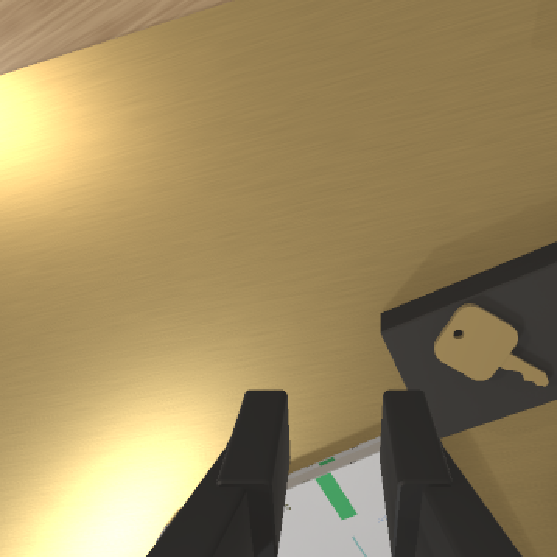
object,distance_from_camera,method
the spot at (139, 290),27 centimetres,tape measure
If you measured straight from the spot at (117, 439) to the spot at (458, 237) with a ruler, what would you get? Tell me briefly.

I get 25.6 centimetres.

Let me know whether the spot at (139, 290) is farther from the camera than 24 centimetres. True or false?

True.

